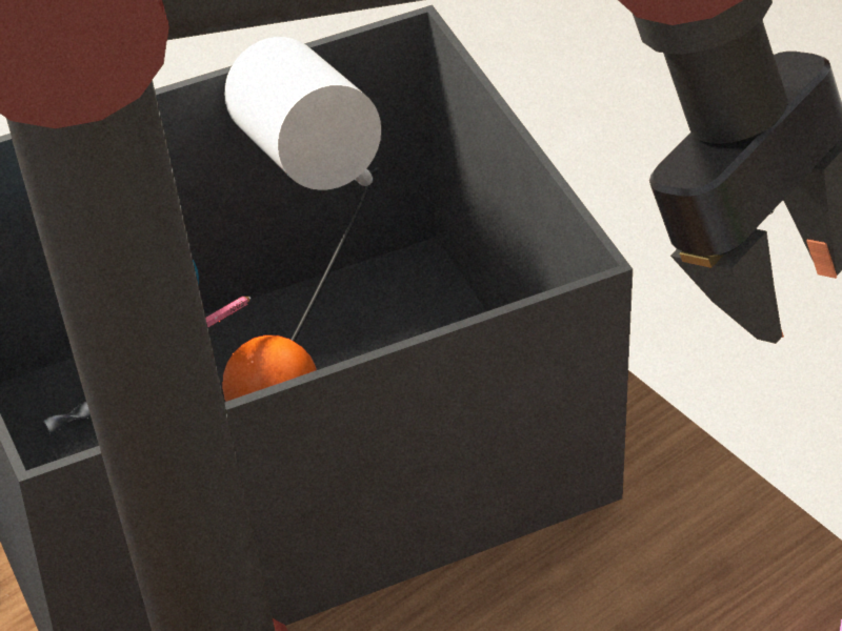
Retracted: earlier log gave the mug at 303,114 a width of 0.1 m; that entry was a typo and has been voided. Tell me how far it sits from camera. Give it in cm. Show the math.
Actual size ~ 7.1 cm
Opposite edges: (272, 158), (342, 76)
Size in pixels = sqrt((342 - 272)**2 + (158 - 76)**2) = 108 px
Focal length ~ 2360 px
Distance = focal length * actual size / size in pixels = 2360 * 7.1 / 108 = 155.1 cm
